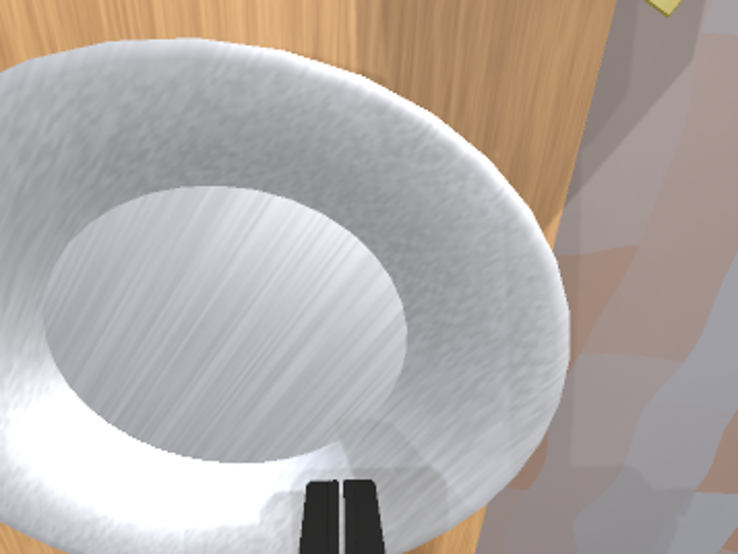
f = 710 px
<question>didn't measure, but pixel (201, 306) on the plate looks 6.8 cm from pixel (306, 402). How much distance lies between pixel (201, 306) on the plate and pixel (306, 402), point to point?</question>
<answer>about 3.7 cm</answer>
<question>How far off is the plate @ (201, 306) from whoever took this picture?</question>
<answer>about 15.3 cm</answer>
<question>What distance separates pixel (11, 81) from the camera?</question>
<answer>about 10.8 cm</answer>
